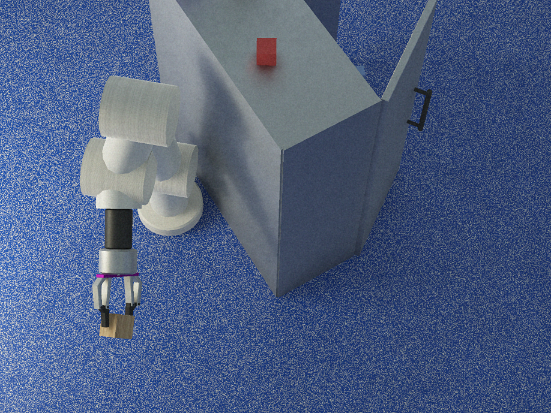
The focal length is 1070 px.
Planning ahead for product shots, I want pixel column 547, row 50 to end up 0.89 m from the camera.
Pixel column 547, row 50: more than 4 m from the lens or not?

No.

